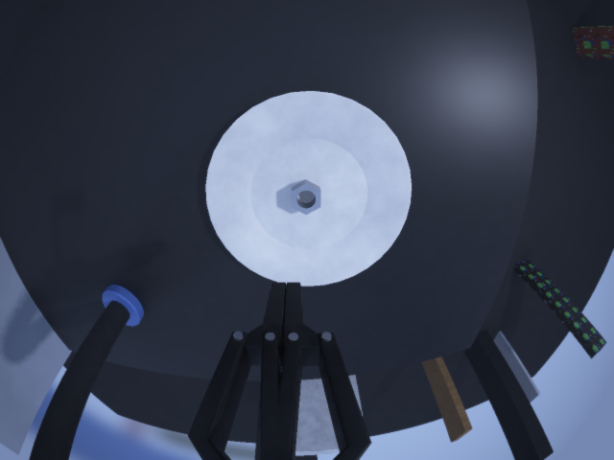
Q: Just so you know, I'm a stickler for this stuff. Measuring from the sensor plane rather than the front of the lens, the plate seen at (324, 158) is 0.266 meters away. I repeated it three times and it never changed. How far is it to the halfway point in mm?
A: 133 millimetres
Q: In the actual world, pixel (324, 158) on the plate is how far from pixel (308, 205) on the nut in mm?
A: 56 millimetres
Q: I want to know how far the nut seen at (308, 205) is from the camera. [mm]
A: 281 millimetres
